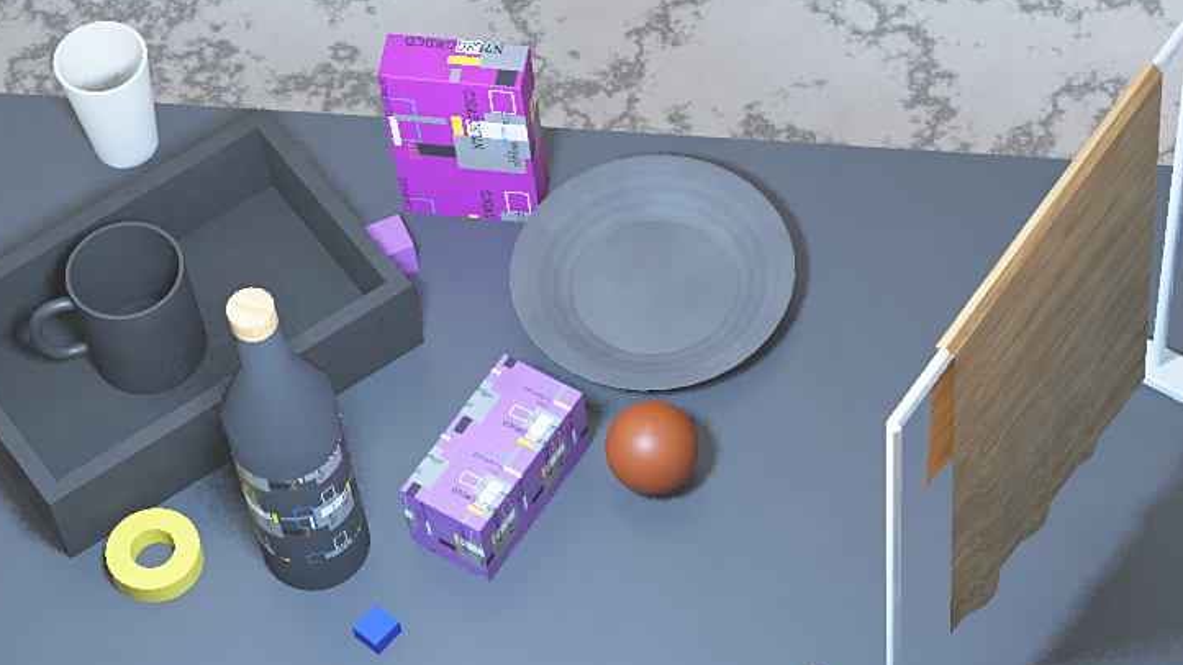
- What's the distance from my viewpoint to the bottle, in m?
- 2.32 m
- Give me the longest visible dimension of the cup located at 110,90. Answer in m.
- 0.11 m
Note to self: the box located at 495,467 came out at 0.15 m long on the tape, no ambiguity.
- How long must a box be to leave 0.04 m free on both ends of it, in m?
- 0.23 m
